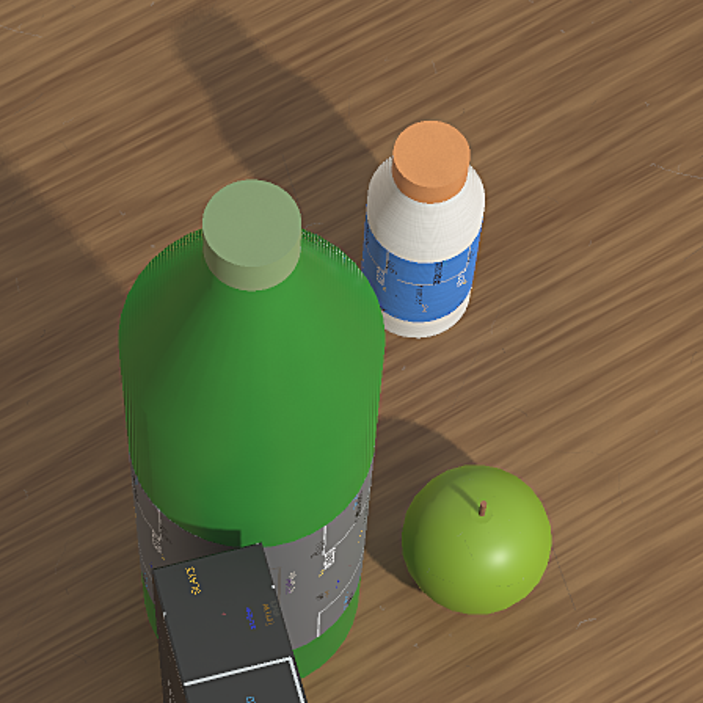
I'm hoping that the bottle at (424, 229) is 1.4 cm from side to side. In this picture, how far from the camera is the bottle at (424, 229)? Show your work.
Real size ≈ 4.5 cm
Edge pixels: (366, 223), (478, 234)
Size in pixels = √((478 - 366)² + (234 - 223)²) = 113 px
Focal length ≈ 2690 px
Depth = focal length × real size / size in pixels = 2690 × 4.5 / 113 = 107.1 cm
